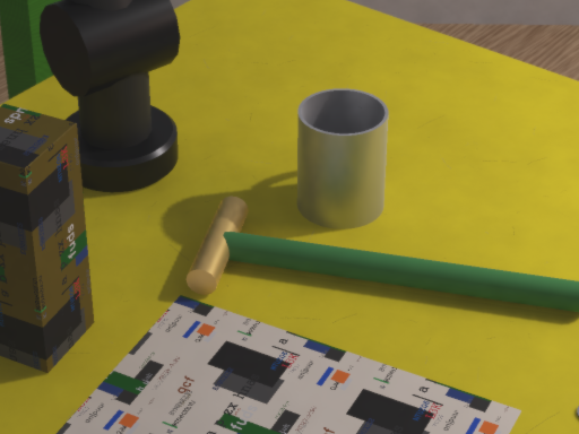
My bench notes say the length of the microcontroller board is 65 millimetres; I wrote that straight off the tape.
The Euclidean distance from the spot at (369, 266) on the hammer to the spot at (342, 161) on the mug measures 98 millimetres.
